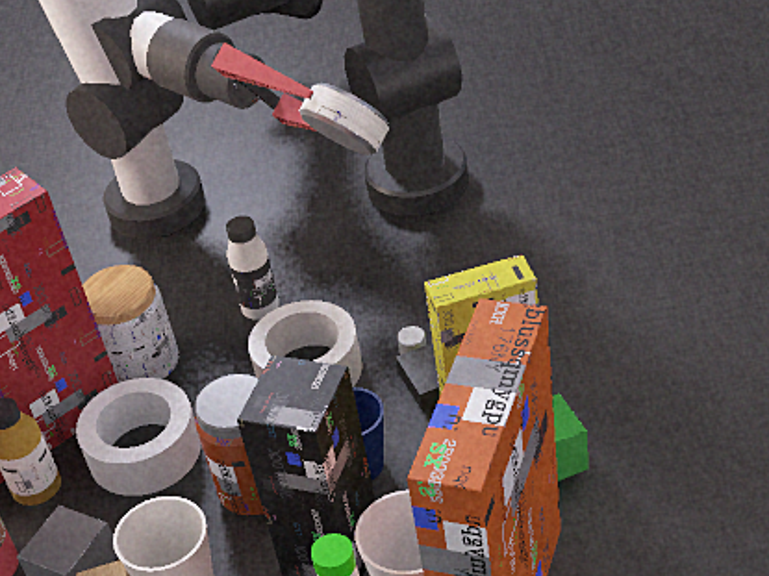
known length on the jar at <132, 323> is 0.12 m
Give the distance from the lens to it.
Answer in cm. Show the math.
Actual size ≈ 12.0 cm (as stated)
Edge pixels: (113, 267), (153, 377)
Apparent size = √((153 − 113)² + (377 − 267)²) = 117 px
Focal length ≈ 1420 px
Depth = focal length × actual size ÷ apparent size = 1420 × 12.0 ÷ 117 = 145.6 cm
